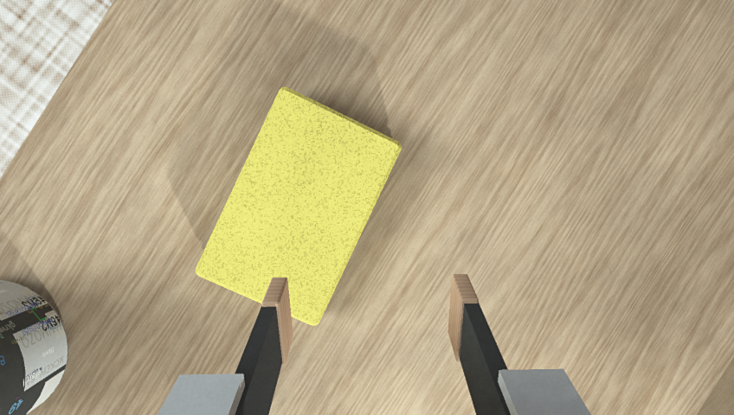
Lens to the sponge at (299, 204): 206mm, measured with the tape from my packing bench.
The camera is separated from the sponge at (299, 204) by 206mm.
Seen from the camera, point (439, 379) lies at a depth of 242mm.
